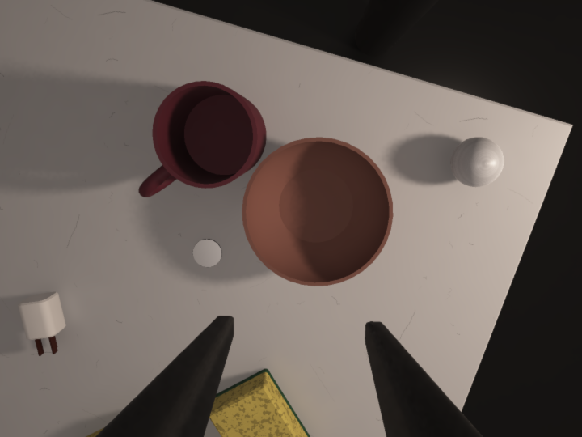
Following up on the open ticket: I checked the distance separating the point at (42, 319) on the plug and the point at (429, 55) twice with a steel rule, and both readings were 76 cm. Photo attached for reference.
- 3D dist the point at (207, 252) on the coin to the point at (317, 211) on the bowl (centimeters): 8
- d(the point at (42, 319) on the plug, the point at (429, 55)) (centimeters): 76
